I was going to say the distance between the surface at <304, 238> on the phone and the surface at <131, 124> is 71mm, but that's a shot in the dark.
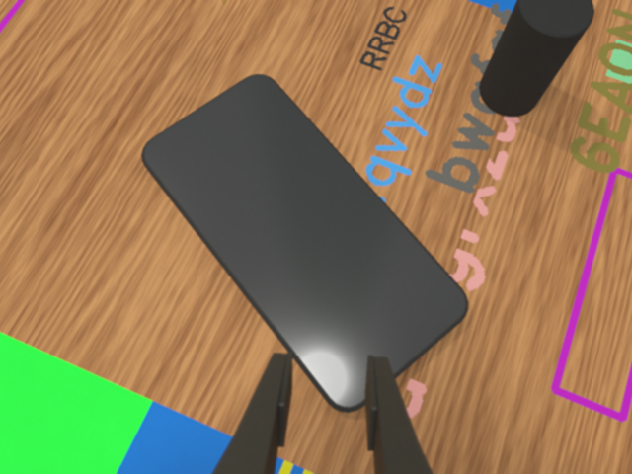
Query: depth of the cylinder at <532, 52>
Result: 202mm.
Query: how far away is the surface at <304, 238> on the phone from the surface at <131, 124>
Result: 97mm.
